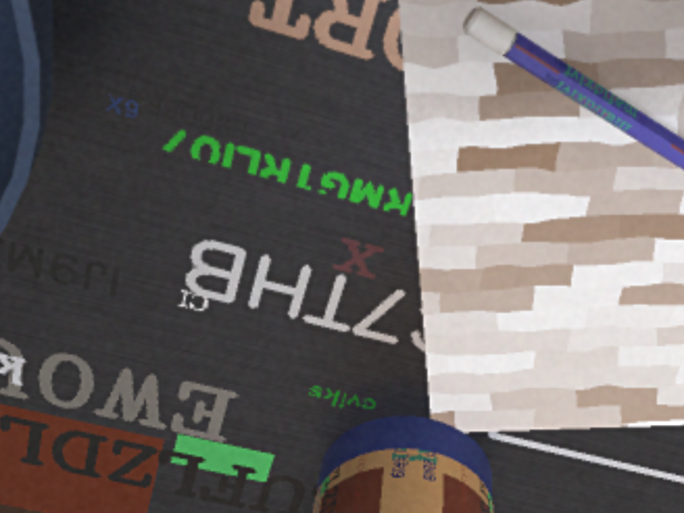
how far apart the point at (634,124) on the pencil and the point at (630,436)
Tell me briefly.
Around 123 mm.
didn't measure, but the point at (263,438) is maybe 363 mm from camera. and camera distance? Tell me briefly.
Roughly 353 mm.
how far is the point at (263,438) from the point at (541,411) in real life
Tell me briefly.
I get 93 mm.
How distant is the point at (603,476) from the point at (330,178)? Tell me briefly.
The distance is about 148 mm.
